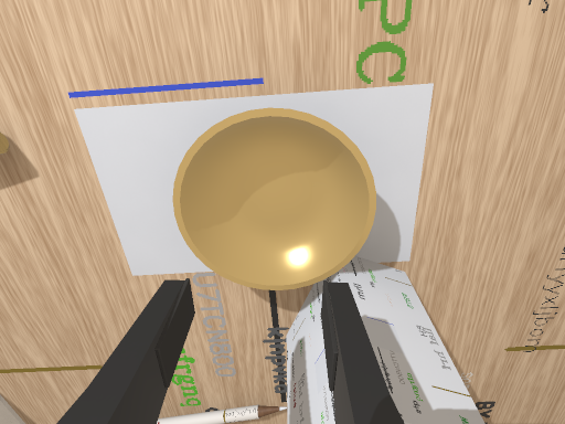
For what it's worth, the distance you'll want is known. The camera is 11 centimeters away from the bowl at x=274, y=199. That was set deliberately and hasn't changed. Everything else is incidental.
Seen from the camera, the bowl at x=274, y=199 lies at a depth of 11 centimeters.
